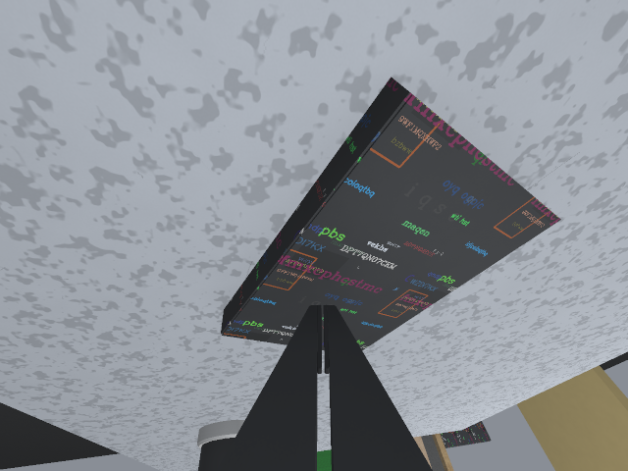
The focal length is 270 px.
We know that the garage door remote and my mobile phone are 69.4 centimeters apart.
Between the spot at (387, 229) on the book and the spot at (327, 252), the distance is 3.1 centimeters.
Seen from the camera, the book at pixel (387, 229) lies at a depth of 12.8 centimeters.
